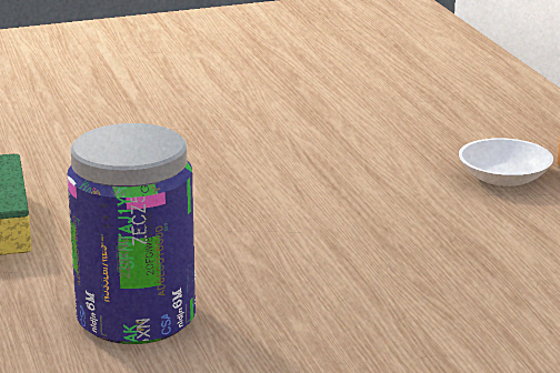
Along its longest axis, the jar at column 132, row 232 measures 152 mm.
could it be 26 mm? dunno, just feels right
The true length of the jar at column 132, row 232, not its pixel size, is 152 mm.
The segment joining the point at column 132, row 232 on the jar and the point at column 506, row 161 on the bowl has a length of 438 mm.
